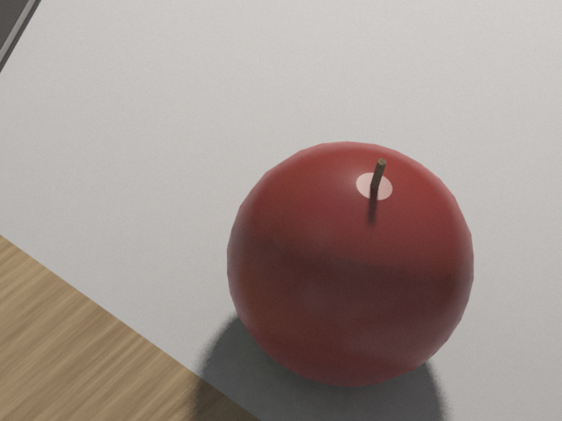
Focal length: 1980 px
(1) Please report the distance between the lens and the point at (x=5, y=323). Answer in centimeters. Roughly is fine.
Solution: about 59 cm
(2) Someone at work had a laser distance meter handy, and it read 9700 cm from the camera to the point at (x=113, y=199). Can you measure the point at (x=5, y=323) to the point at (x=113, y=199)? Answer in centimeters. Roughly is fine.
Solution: about 6 cm
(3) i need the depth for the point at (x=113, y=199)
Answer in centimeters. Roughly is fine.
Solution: About 63 cm, going by the photo. Is 9700 cm a typo?
